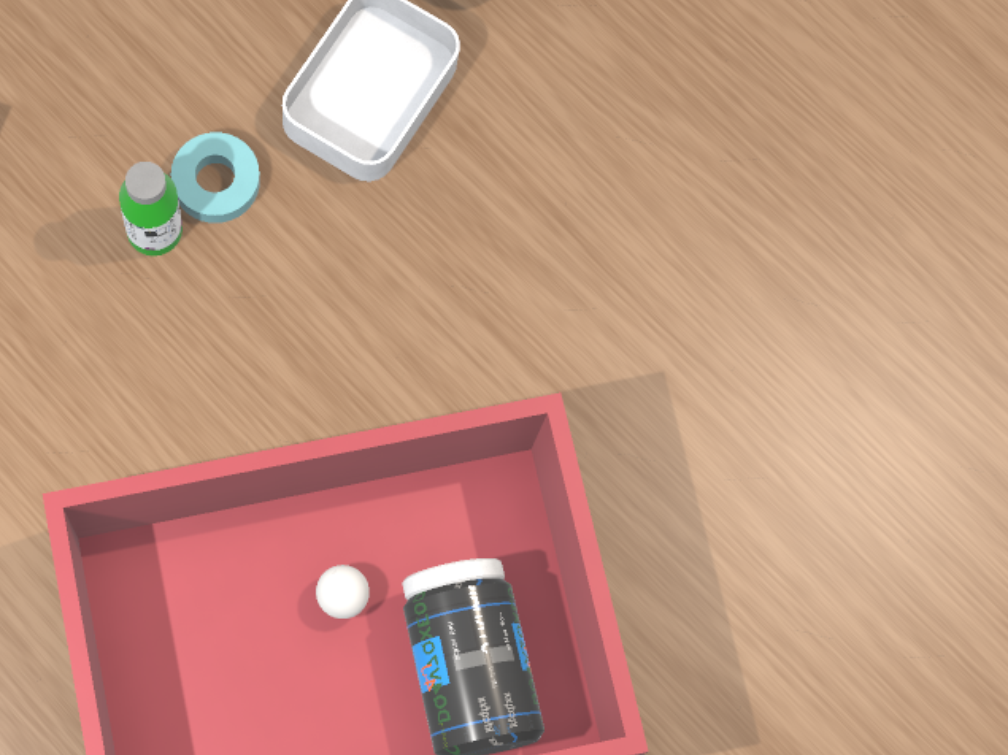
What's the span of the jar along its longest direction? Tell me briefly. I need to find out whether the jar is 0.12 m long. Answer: The longest visible dimension of the jar is 0.14 m.
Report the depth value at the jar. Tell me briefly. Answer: The distance between the lens and the jar is 1.58 m.
